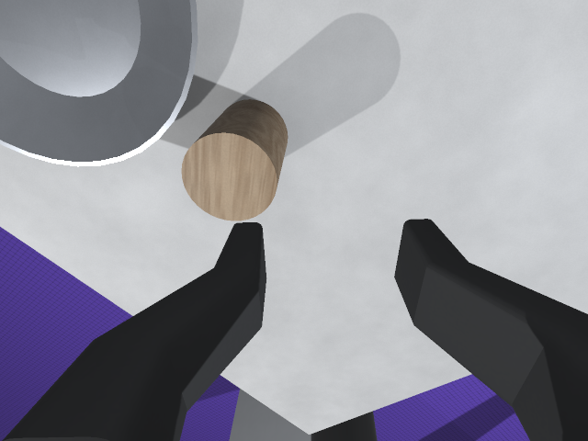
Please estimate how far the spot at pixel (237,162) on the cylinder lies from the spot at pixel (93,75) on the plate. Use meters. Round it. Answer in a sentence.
The distance from the spot at pixel (237,162) on the cylinder to the spot at pixel (93,75) on the plate is 0.12 m.
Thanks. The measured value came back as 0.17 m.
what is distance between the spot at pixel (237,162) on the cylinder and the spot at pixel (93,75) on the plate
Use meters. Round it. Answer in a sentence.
Going straight from the spot at pixel (237,162) on the cylinder to the spot at pixel (93,75) on the plate covers 0.17 m.
